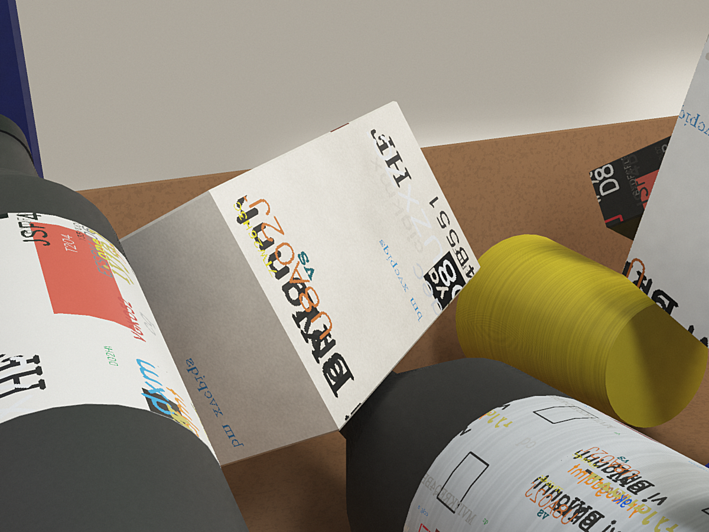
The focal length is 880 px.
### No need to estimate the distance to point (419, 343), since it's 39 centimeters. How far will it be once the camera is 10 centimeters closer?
29 centimeters

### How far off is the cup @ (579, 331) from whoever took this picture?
29.8 centimeters

